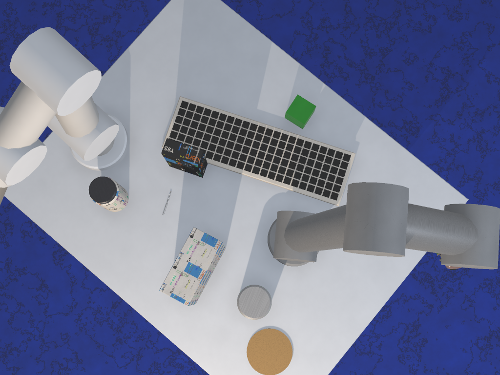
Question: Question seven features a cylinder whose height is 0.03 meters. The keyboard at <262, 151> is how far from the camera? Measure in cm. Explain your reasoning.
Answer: Real span ≈ 13.0 cm
Endpoints: (250, 176), (267, 124)
Span in pixels = √((267 - 250)² + (176 - 124)²) = 55 px
Focal length ≈ 700 px
Depth = focal length × real span / span in pixels = 700 × 13.0 / 55 = 165.5 cm
